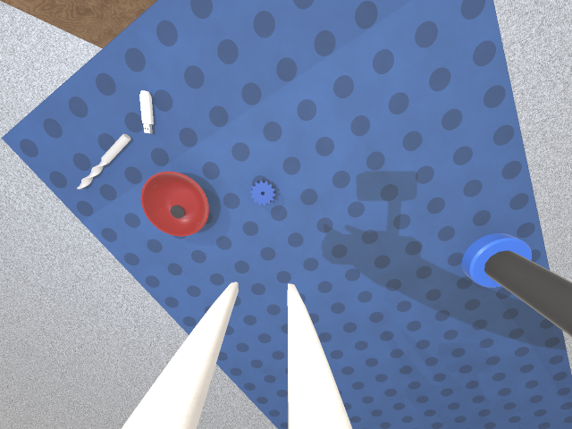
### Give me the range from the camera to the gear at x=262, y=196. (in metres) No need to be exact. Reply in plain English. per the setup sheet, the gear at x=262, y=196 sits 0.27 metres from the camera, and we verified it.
The camera is 0.27 metres from the gear at x=262, y=196.

